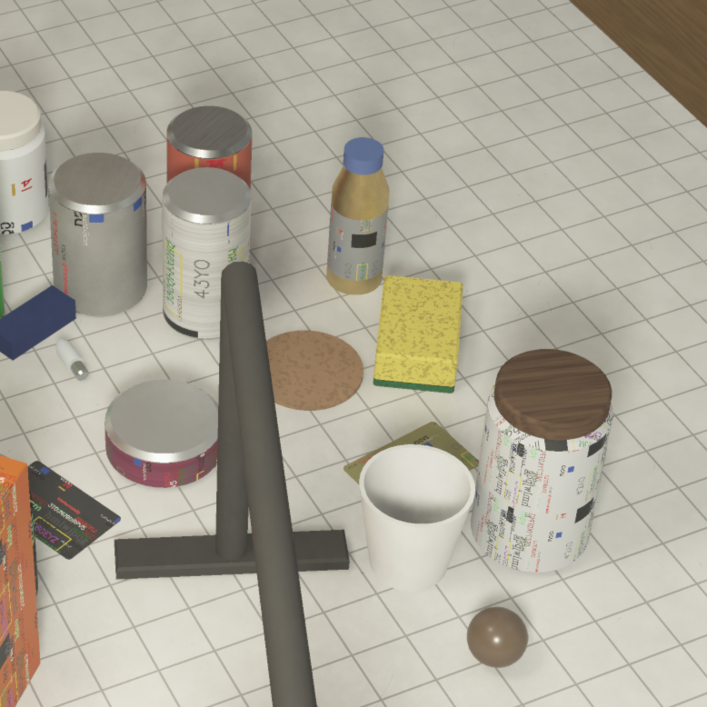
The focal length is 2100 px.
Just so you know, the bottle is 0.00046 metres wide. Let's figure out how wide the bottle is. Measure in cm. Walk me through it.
0.00046 metres can't be right, so I'll go by the picture.
Depth ≈ 160.7 cm
Endpoints: (330, 214), (386, 218)
Apparent size = √((386 - 330)² + (218 - 214)²) = 56 px
True size = depth × apparent size / focal length = 160.7 × 56 / 2100 = 4.3 cm
